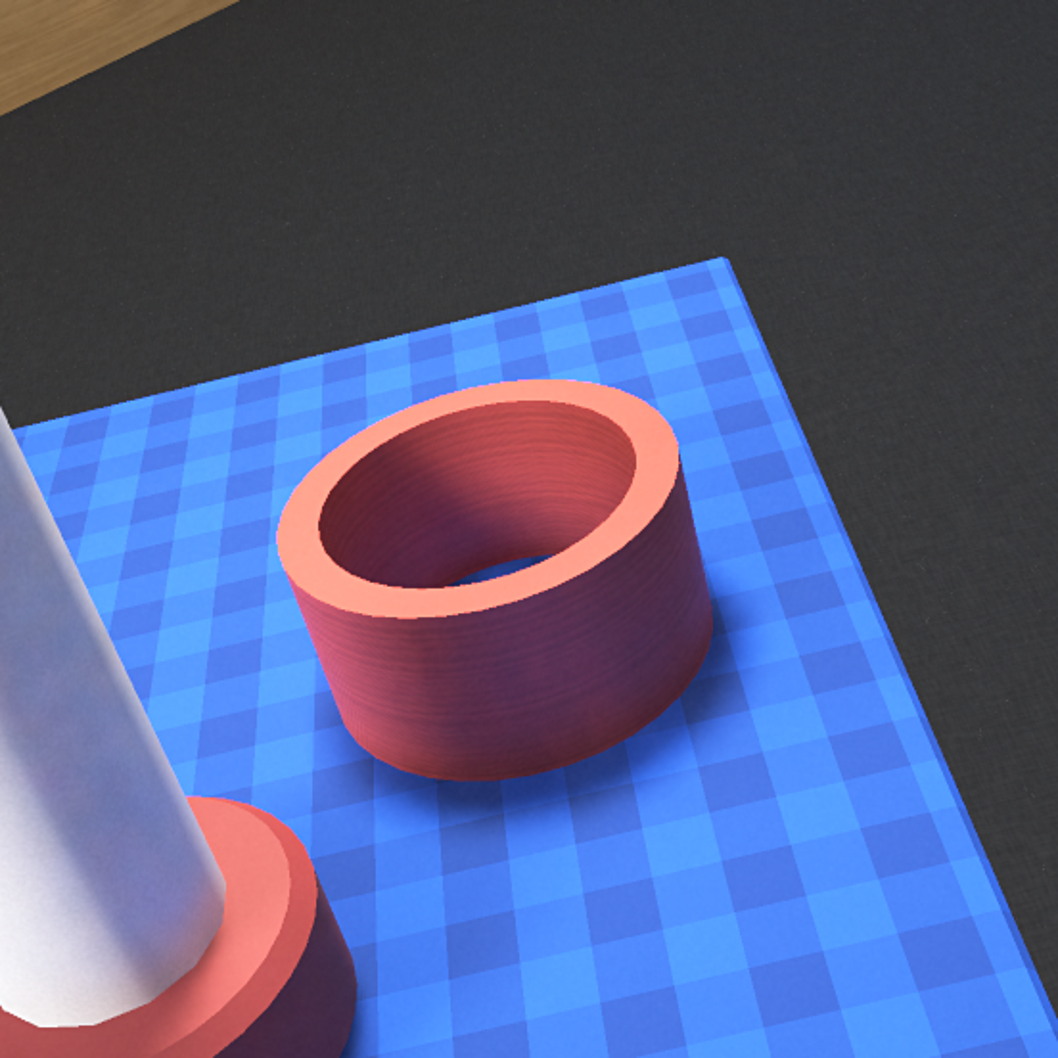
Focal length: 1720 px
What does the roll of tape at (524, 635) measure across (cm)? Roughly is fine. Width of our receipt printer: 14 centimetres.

9 centimetres.

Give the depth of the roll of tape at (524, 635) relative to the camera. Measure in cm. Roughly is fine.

37 centimetres.

